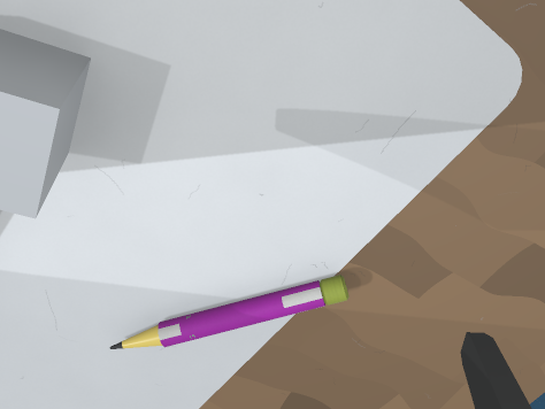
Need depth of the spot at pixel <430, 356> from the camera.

approximately 248mm

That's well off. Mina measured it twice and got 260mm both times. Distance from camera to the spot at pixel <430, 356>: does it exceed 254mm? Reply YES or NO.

YES

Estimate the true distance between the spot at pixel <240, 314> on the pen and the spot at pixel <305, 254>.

approximately 33mm

